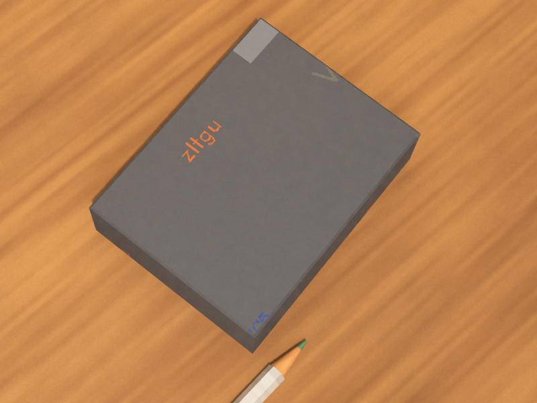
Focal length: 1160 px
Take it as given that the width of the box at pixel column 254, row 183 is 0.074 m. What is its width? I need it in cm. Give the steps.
True size ≈ 7.4 cm (as stated)
Answer: 7.4 cm
